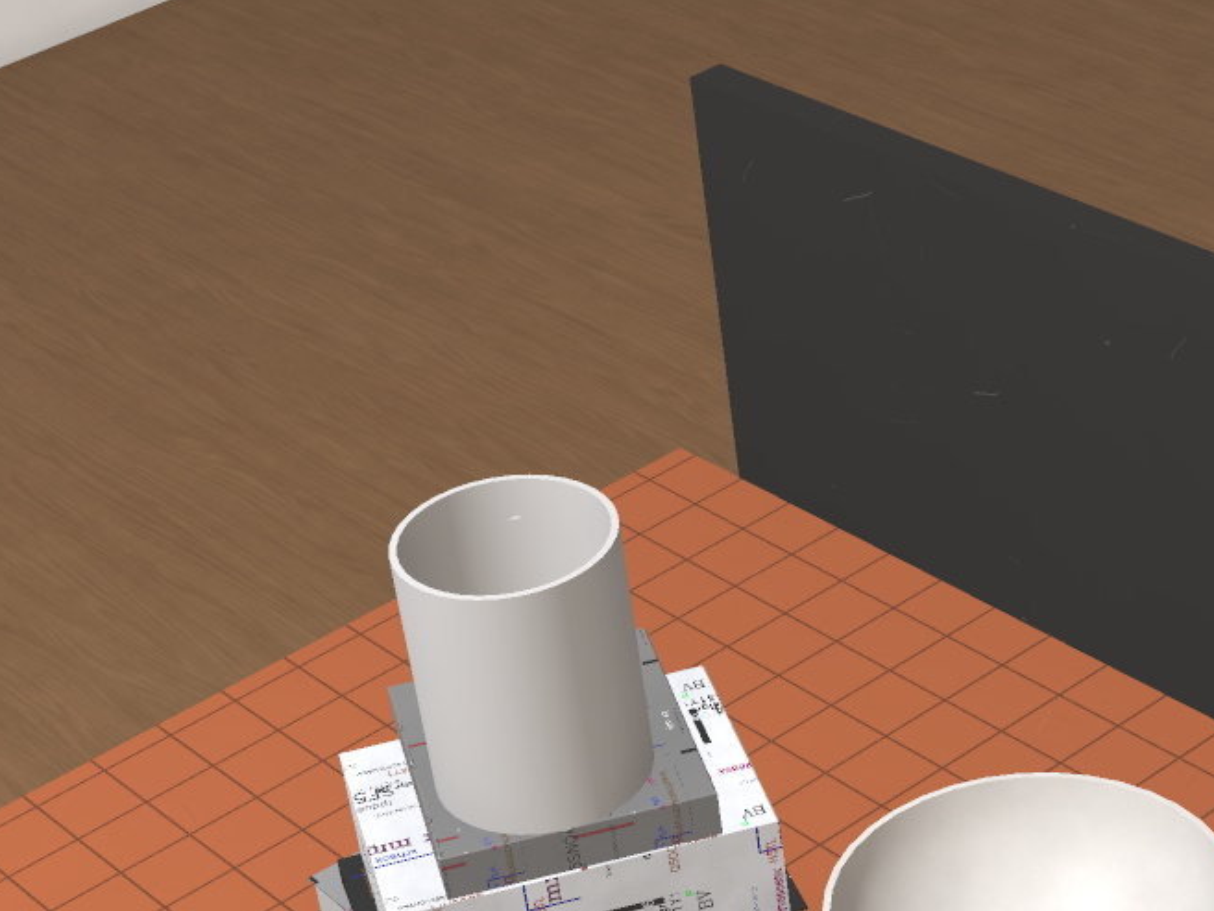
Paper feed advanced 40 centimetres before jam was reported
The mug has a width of 8 centimetres.
